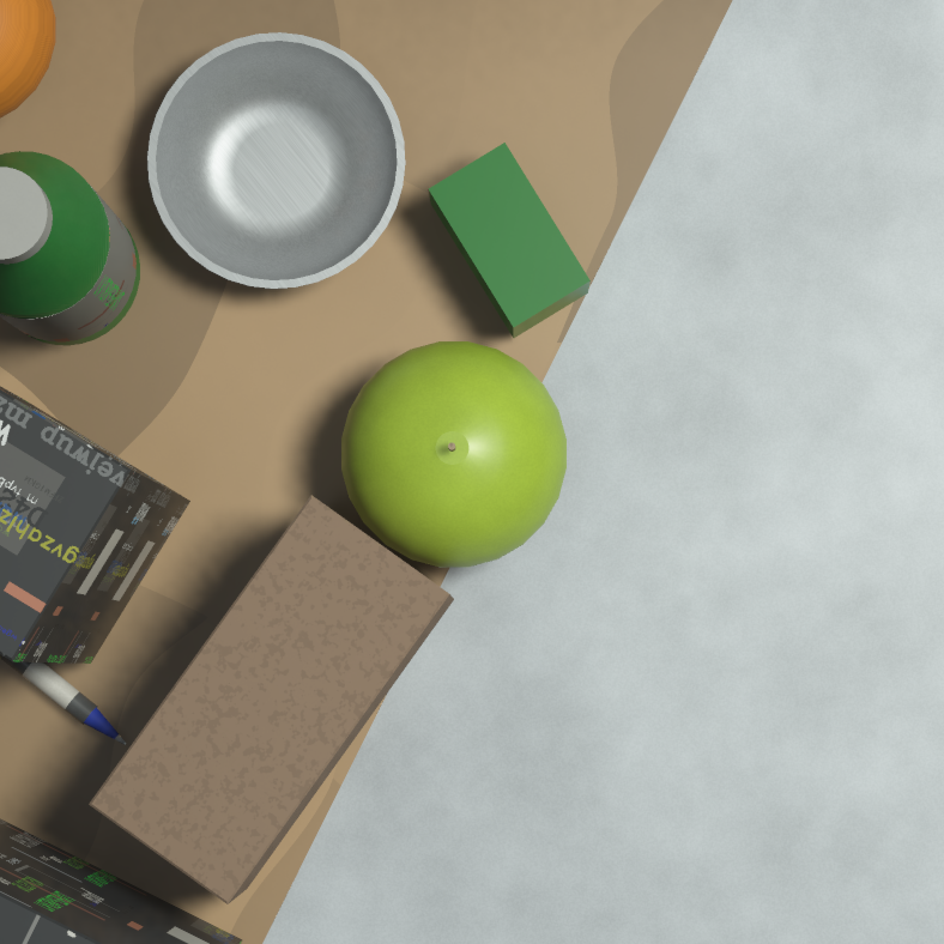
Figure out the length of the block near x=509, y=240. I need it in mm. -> 62
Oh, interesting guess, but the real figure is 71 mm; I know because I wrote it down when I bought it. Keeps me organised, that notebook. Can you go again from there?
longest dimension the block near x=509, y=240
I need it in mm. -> 71
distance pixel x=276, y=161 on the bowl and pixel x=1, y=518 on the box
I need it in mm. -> 291
